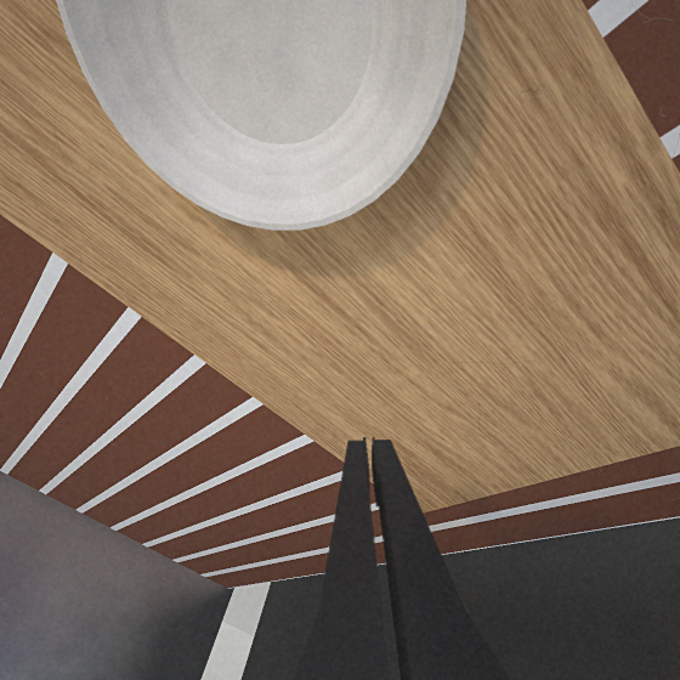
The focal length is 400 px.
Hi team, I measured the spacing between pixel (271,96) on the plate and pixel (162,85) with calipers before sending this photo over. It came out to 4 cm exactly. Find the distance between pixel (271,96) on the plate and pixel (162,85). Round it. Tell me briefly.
From what you told me, 4 cm.
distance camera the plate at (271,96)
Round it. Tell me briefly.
14 cm.
